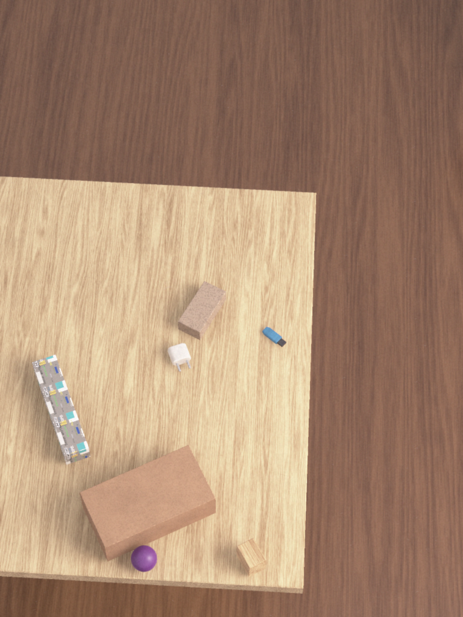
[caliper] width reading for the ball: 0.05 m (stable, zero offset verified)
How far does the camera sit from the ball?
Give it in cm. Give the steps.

Physical size = 5.0 cm (as stated)
Edges: (131, 558), (157, 558)
Size in the image = 157 - 131 = 26 px
Focal length ≈ 1410 px
Depth = focal length × physical size / size in the image = 1410 × 5.0 / 26 = 271.2 cm
